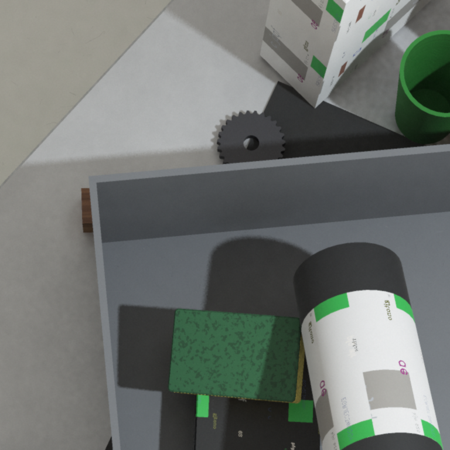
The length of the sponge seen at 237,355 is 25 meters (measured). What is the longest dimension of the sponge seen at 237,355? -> It looks closer to 0.09 meters, so I'd double-check that 25 meters.
